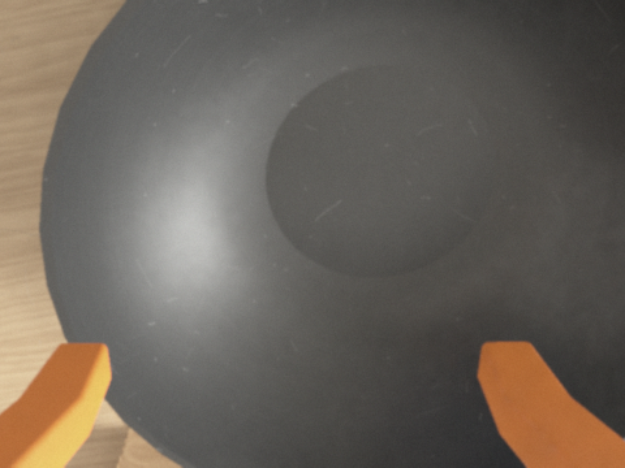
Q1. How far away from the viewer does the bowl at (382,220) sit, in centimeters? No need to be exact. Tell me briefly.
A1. About 25 cm from the camera.

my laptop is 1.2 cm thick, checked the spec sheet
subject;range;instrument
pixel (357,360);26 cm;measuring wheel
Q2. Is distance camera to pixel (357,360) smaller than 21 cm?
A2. Nope.

